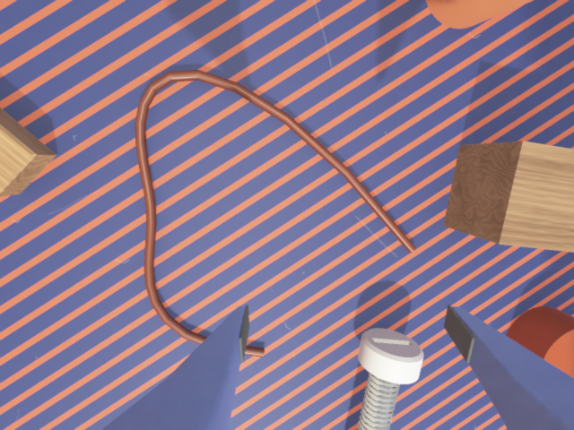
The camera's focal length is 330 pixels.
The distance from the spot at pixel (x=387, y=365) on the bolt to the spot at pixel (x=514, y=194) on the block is 0.116 m.
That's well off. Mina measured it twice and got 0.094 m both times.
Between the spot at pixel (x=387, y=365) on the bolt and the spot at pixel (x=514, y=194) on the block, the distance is 0.094 m.
